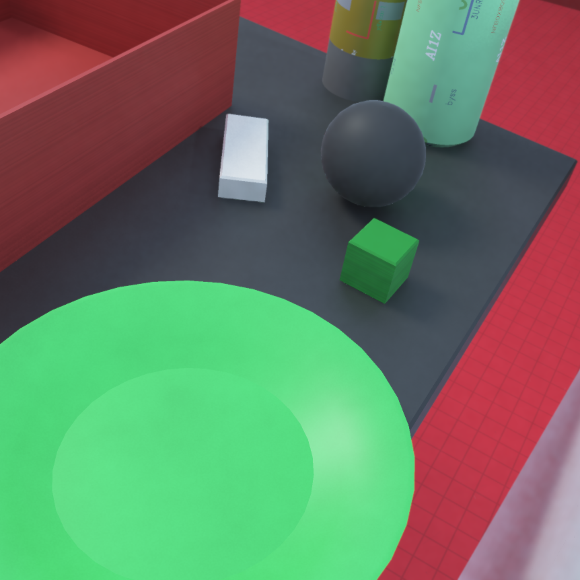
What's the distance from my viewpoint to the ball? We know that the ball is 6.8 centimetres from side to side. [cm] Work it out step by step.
True span ≈ 6.8 cm, as given
Opposite edges: (321, 153), (425, 153)
Apparent span = 425 - 321 = 104 px
Focal length ≈ 720 px
Depth = focal length * true span / apparent span = 720 * 6.8 / 104 = 47.1 cm
